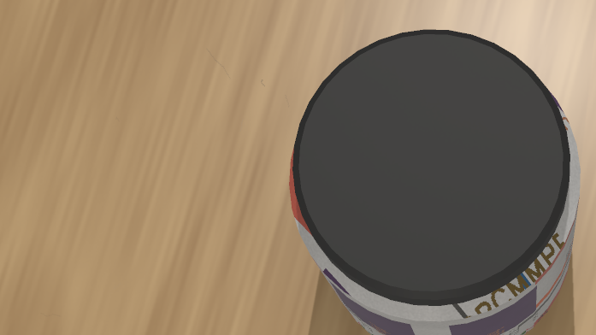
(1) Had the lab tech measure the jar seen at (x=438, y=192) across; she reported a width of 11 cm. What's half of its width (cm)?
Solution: That comes to 5.5 cm.
